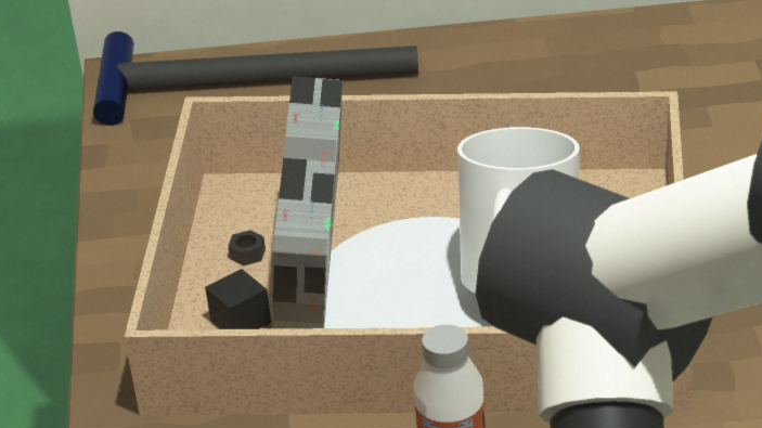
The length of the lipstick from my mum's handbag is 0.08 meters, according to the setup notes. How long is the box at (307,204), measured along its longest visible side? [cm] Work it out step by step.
Distance from the camera ≈ 156.6 cm
Opposite edges: (295, 327), (317, 78)
Size in the image = √((317 - 295)² + (327 - 78)²) = 250 px
Focal length ≈ 2090 px
Physical size = distance from the camera × size in the image / focal length = 156.6 × 250 / 2090 = 18.7 cm
